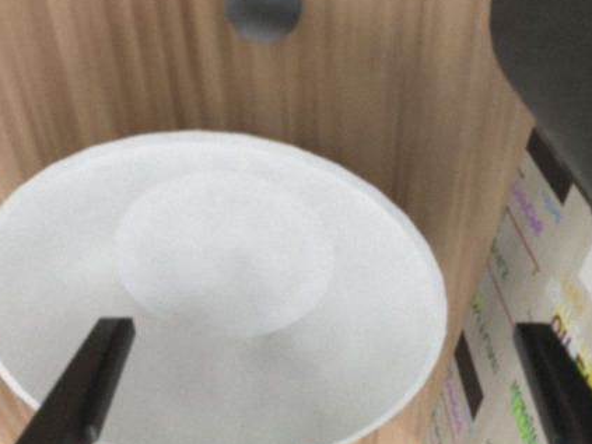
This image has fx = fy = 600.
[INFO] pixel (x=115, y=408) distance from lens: 8.7 in.
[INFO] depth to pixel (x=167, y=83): 6.9 in.
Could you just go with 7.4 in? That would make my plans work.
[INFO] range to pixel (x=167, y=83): 6.9 in.
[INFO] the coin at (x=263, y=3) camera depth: 6.3 in.
